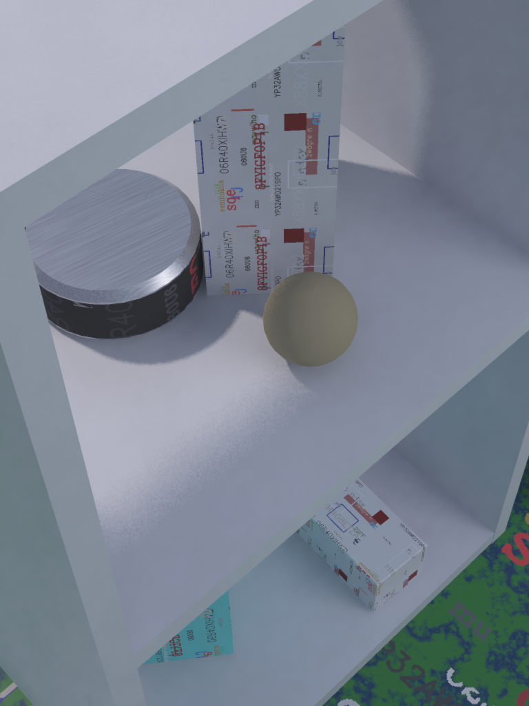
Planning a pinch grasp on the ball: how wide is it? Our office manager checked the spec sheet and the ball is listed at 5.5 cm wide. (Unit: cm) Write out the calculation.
True size = 5.5 cm, as given
Answer: 5.5 cm
